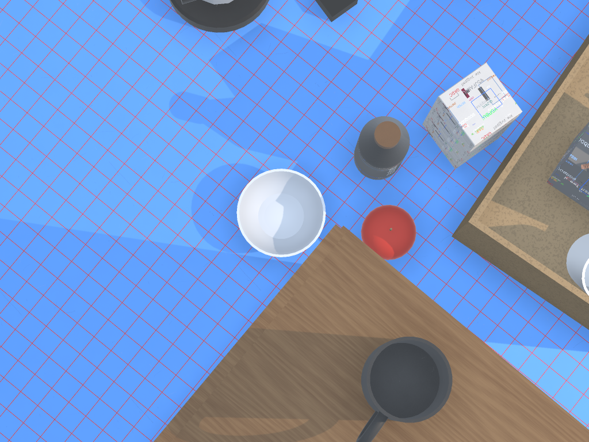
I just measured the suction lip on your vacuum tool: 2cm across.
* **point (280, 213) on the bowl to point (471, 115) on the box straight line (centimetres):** 30
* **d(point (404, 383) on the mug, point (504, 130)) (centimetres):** 56
